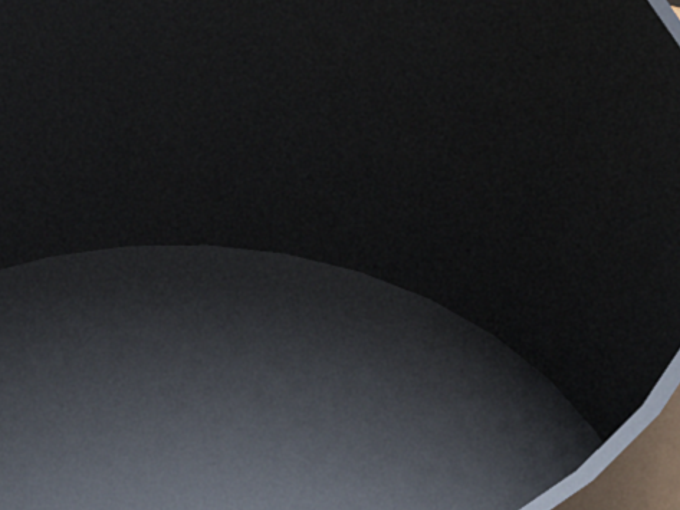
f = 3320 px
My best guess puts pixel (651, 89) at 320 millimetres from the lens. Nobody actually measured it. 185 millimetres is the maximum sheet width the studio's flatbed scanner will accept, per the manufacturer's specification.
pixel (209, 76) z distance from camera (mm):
658
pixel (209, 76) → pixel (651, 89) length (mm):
111
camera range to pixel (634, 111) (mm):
592
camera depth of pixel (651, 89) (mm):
582
